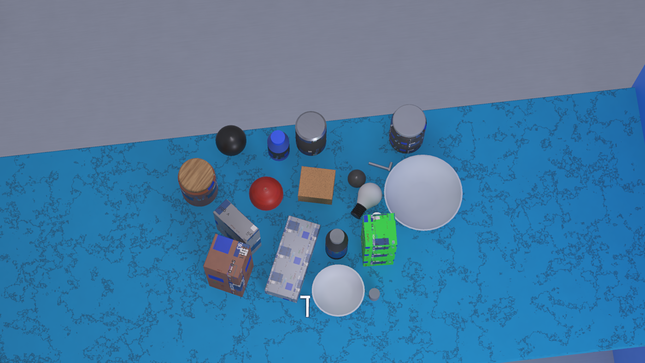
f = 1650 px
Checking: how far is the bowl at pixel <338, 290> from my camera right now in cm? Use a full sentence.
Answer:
The bowl at pixel <338, 290> has a depth from the camera of 350 cm.
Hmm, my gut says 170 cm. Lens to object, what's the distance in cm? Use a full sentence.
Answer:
The z-distance from the camera to the bowl at pixel <338, 290> is 350 cm.
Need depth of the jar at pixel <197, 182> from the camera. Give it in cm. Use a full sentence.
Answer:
The jar at pixel <197, 182> is at a depth of 343 cm.
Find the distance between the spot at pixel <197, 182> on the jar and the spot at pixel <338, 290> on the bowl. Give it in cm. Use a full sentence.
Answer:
The Euclidean distance from the spot at pixel <197, 182> on the jar to the spot at pixel <338, 290> on the bowl measures 38 cm.
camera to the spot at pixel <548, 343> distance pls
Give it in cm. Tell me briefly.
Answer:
The spot at pixel <548, 343> sits 347 cm from the camera.
